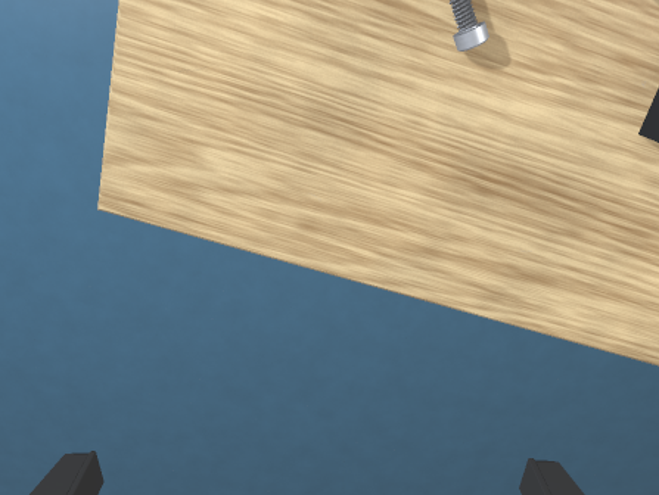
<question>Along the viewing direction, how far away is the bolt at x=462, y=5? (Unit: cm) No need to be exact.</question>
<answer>That's 17 cm.</answer>
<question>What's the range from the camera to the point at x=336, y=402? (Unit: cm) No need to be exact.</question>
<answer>119 cm, roughly.</answer>
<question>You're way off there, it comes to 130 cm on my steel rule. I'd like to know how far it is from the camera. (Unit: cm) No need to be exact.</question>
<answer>That's 130 cm.</answer>
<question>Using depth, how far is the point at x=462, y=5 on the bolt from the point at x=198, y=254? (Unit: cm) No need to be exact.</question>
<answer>It comes to 97 cm.</answer>
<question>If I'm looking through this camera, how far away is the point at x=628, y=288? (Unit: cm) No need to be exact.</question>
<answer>That's 26 cm.</answer>
